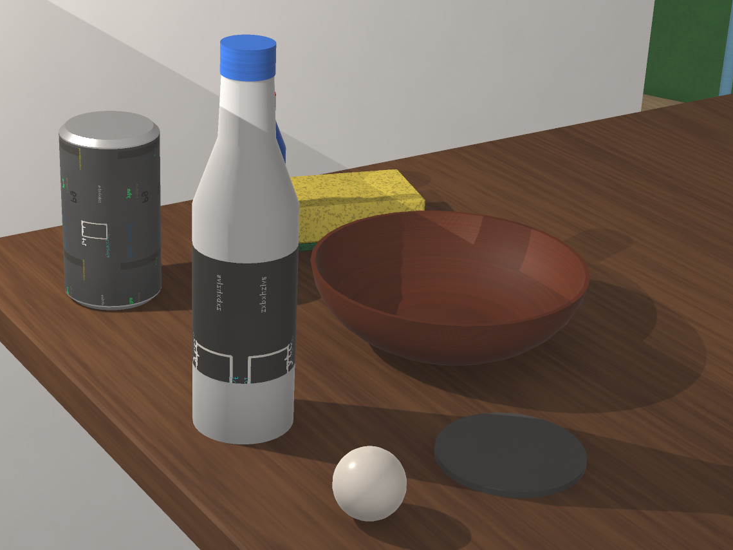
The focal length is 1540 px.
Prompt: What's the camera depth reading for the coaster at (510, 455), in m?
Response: Approx. 0.889 m

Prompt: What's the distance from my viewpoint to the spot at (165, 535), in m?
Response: Approx. 1.728 m

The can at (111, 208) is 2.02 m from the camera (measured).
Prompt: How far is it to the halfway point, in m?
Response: 1.01 m

